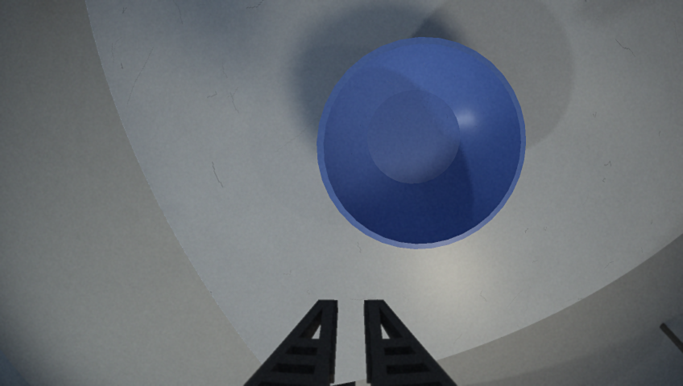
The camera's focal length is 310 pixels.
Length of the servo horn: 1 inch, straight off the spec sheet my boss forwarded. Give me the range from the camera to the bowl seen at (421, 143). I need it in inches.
It's 7 inches away.
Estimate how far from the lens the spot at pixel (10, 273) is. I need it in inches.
The camera is 47 inches from the spot at pixel (10, 273).
